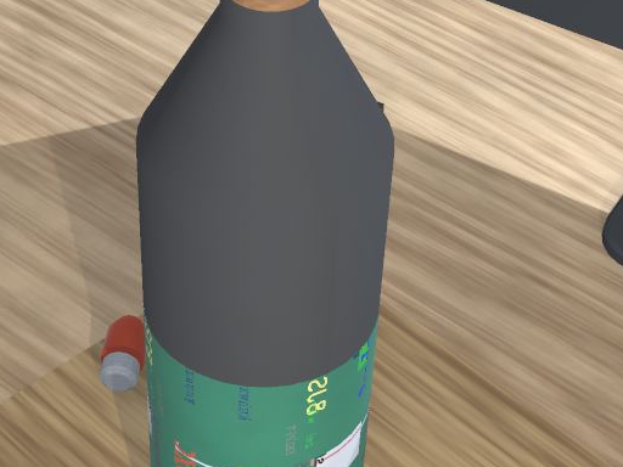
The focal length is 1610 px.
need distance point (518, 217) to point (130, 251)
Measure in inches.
8.3
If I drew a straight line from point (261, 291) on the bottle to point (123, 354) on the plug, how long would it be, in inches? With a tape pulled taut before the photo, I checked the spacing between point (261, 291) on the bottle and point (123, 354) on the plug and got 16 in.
16
